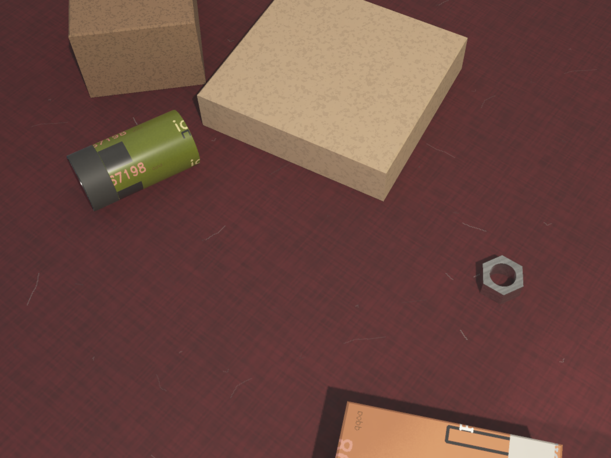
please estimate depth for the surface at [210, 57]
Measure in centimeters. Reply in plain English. The camera sees the surface at [210, 57] at a depth of 40.4 centimeters.
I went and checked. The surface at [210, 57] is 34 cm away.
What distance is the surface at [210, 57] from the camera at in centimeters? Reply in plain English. The depth of the surface at [210, 57] is 34 centimeters.
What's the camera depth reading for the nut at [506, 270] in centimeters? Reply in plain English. The nut at [506, 270] sits 27.8 centimeters from the camera.
